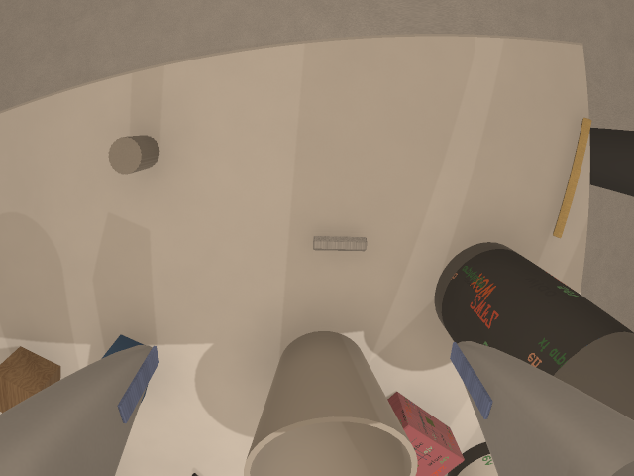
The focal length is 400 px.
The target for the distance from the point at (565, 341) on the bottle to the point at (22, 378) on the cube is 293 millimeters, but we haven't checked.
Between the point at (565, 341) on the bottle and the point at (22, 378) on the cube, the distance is 332 millimeters.
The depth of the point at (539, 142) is 226 millimeters.
